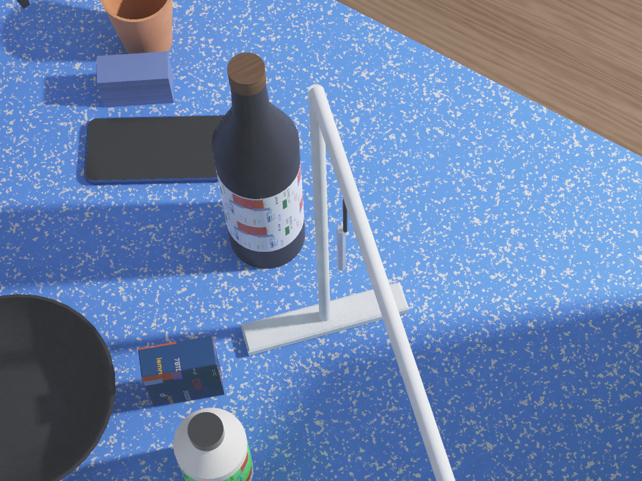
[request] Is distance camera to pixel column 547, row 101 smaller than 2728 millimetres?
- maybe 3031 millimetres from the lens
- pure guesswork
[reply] Yes
